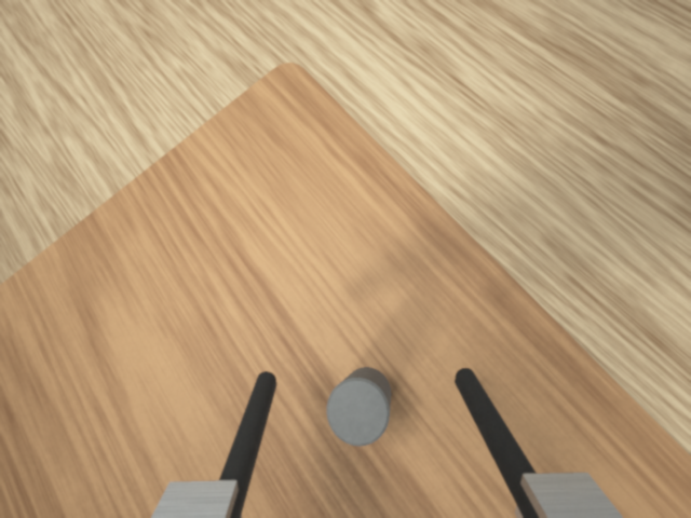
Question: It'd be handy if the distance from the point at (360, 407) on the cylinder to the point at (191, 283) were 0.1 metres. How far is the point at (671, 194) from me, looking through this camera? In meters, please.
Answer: I'd estimate 0.18 metres.

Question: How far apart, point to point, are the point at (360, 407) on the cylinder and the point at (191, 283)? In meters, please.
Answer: It comes to 0.14 metres.

